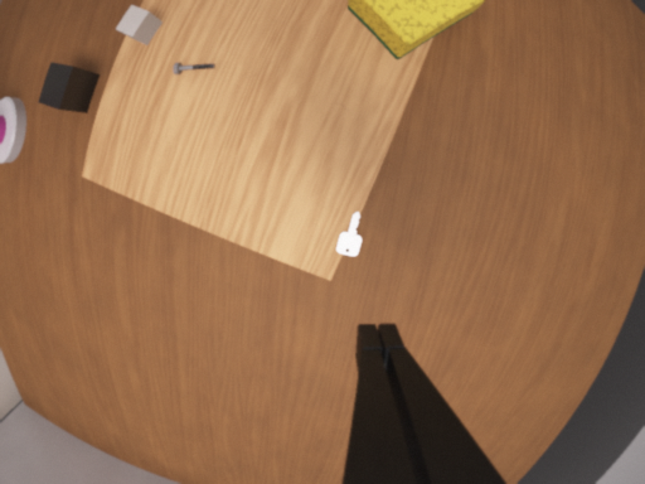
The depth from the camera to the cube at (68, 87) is 18.8 centimetres.
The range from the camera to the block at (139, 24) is 18.6 centimetres.
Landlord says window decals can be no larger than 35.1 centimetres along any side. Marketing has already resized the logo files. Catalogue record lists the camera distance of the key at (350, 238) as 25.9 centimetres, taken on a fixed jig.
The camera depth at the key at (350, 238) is 25.9 centimetres.
